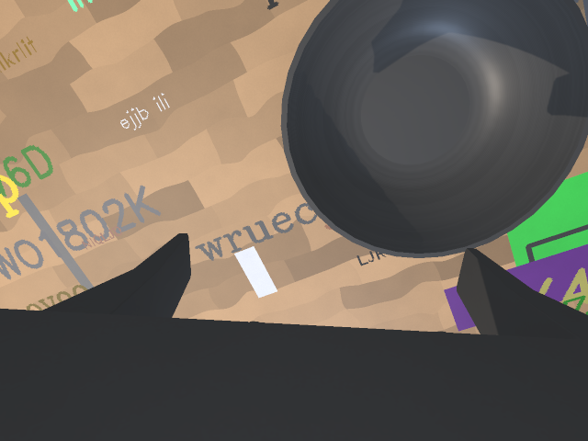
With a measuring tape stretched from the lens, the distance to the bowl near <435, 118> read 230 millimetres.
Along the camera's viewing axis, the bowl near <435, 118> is 230 millimetres out.
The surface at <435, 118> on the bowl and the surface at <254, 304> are 179 millimetres apart.
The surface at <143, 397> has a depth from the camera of 50 millimetres.
